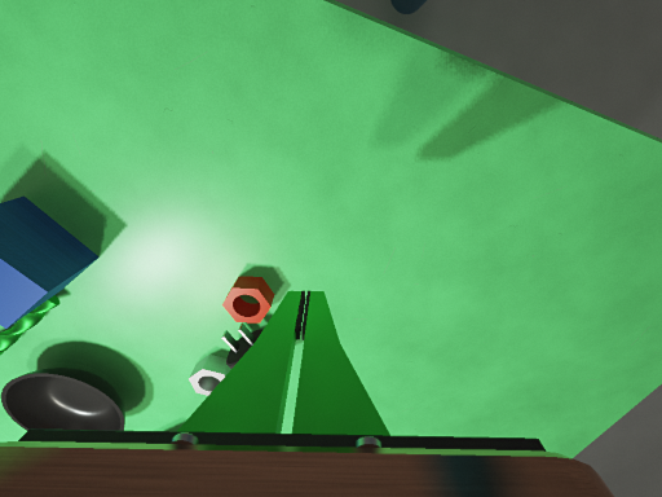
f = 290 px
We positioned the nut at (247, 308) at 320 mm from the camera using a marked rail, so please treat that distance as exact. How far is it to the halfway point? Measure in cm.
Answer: 16 centimetres
